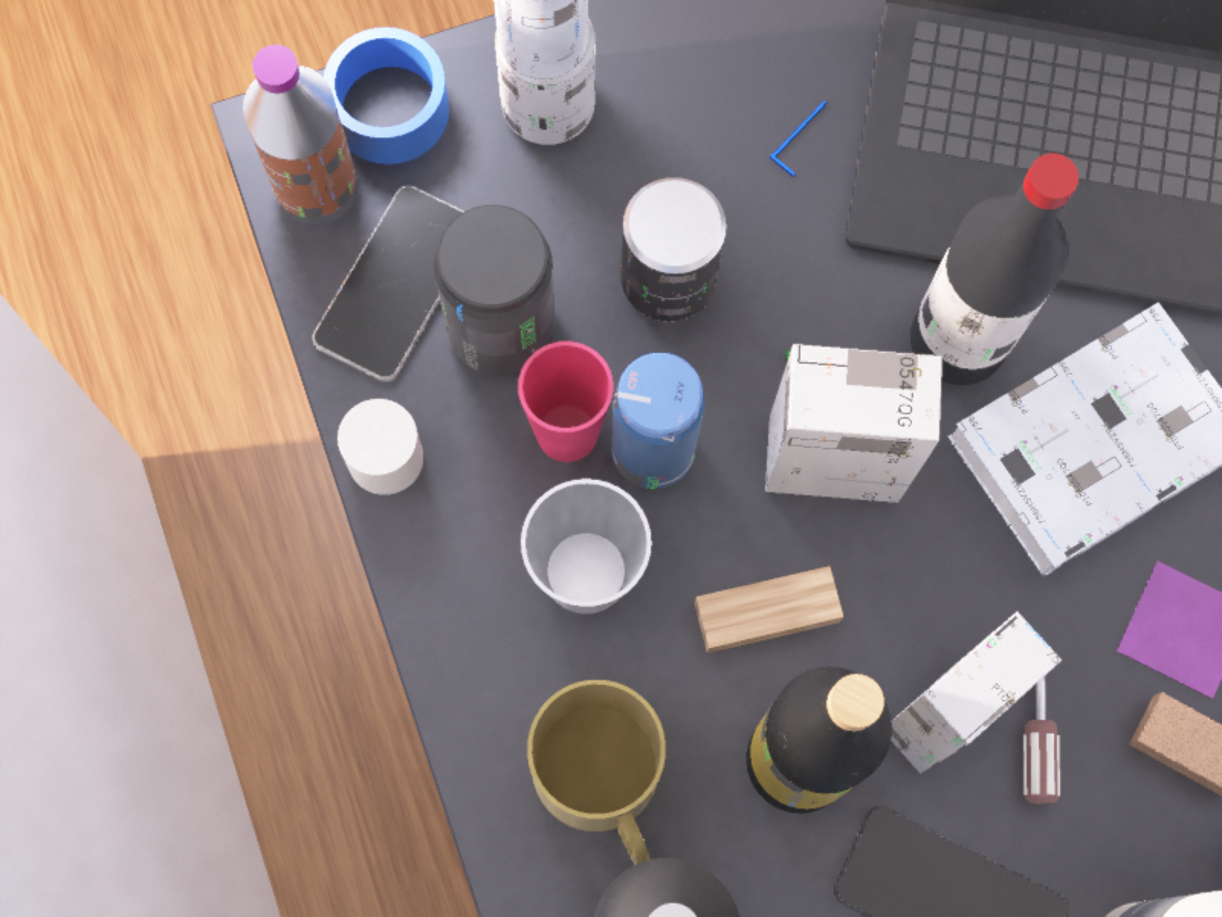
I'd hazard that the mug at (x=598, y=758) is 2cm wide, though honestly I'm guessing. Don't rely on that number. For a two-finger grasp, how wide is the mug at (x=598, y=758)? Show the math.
Distance from the camera ≈ 133.4 cm
Edges: (529, 757), (659, 778)
Apparent size = √((659 − 529)² + (778 − 757)²) = 132 px
Focal length ≈ 1860 px
Actual size = distance from the camera × apparent size ÷ focal length = 133.4 × 132 ÷ 1860 = 9.5 cm
